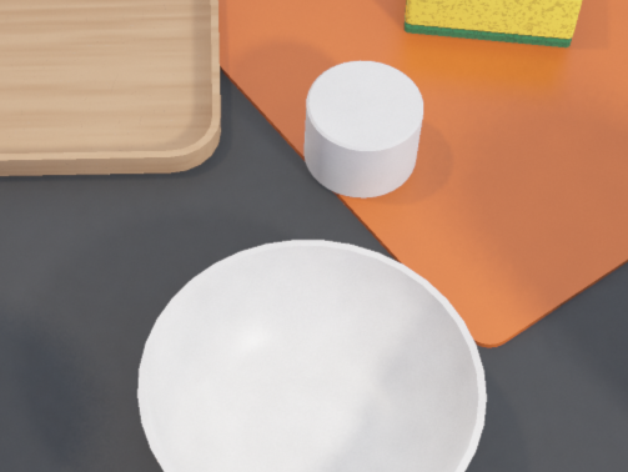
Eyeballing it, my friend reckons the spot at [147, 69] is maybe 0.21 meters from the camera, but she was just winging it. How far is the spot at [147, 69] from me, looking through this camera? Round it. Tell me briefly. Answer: Looks like 0.75 meters.
